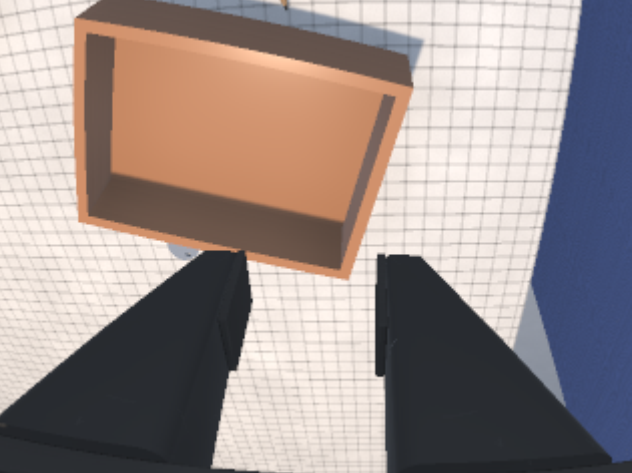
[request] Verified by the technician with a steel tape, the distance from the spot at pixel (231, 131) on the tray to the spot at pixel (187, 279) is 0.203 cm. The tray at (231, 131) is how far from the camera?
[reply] 0.294 m.
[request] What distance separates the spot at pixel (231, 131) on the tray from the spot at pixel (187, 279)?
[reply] 0.203 cm can't be right. It looks like about 0.203 m.
